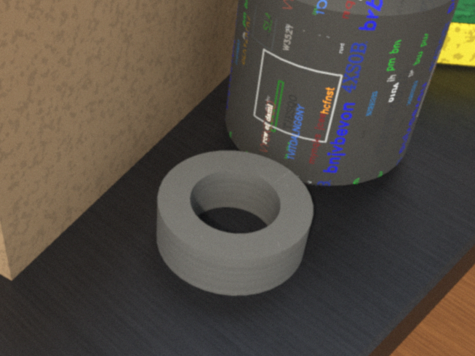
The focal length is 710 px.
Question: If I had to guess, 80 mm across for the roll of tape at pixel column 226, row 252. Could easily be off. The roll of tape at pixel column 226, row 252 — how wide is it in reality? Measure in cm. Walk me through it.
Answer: Depth ≈ 24.3 cm
Edges: (157, 220), (310, 225)
Apparent span = sqrt((310 - 157)^2 + (225 - 220)^2) = 153 px
Real span = depth * apparent span / focal length = 24.3 * 153 / 710 = 5.2 cm
